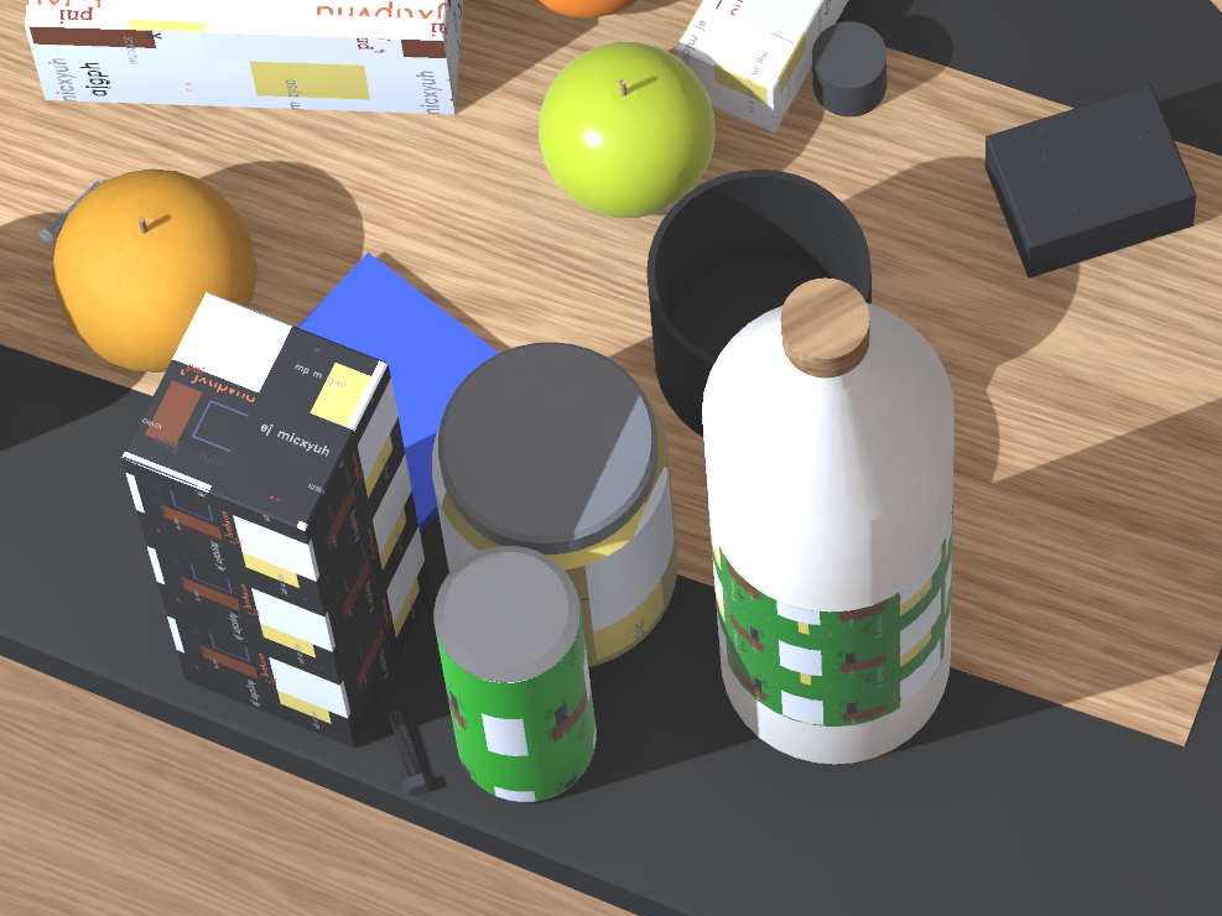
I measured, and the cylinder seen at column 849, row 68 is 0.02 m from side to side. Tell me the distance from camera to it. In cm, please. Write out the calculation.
True size ≈ 2.0 cm (from the question)
Endpoints: (812, 69), (885, 69)
Size in pixels = 885 − 812 = 73 px
Focal length ≈ 6410 px
Depth = focal length × true size ÷ size in pixels = 6410 × 2.0 ÷ 73 = 175.6 cm
